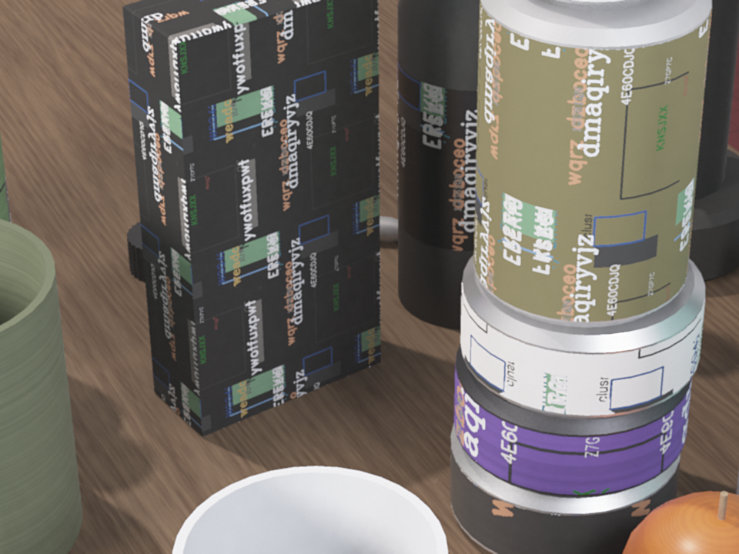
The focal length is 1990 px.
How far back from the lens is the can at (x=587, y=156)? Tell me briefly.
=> Estimated at 62.5 centimetres.
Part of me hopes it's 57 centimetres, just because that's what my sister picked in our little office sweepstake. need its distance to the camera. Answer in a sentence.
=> It's 62.5 centimetres away.
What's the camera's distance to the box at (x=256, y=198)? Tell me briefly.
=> Approximately 75 centimetres.
